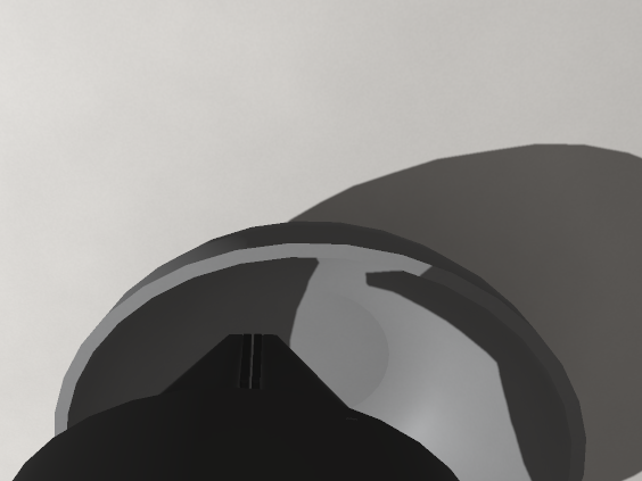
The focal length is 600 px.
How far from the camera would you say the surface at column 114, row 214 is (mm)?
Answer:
164
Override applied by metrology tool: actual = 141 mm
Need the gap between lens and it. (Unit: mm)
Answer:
141
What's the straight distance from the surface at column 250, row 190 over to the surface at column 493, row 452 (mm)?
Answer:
83
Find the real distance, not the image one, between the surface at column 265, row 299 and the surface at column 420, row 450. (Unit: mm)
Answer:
87
